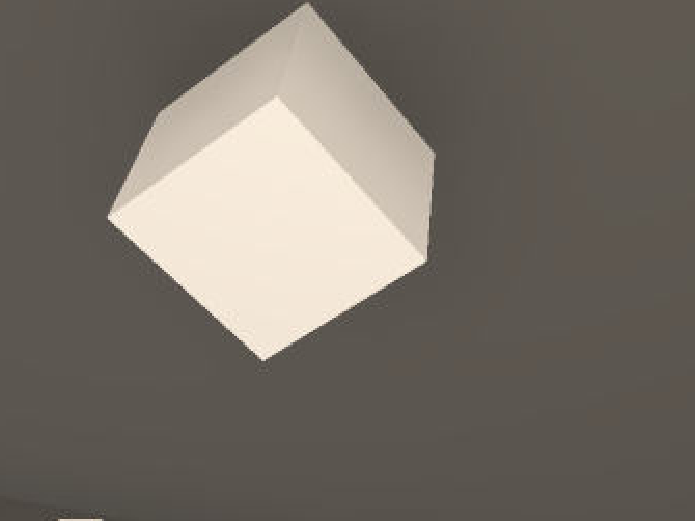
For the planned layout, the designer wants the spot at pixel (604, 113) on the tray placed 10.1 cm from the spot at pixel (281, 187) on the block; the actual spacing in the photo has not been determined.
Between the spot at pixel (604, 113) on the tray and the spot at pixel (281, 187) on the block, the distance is 6.3 cm.
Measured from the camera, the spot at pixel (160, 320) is 23.6 cm away.
